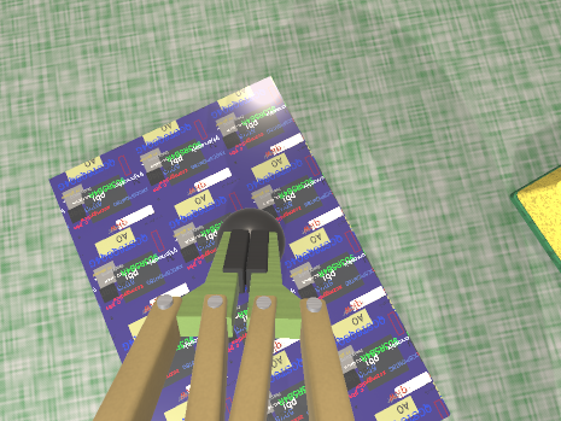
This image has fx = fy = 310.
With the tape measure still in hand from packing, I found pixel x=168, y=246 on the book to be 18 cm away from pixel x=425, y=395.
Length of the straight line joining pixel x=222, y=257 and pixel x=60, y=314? Approx. 16.8 cm.
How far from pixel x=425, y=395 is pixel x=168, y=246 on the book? 18 cm.
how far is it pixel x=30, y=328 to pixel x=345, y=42 Approx. 30.4 cm.
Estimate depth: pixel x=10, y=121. Approx. 22.5 cm.
